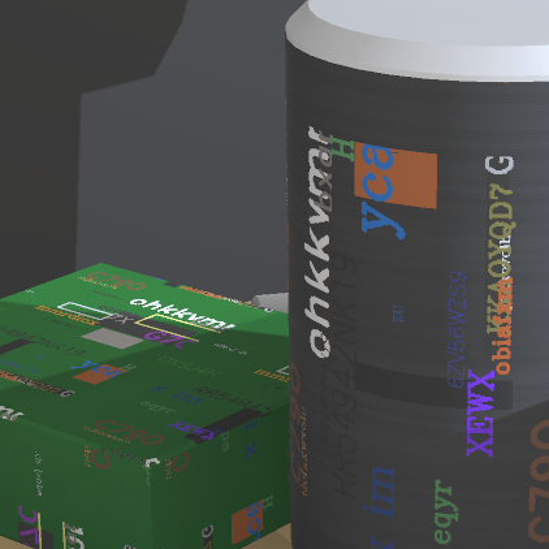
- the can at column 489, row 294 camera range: 389 mm
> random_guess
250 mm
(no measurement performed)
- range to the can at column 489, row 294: 389 mm
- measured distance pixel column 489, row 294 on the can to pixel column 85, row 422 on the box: 95 mm
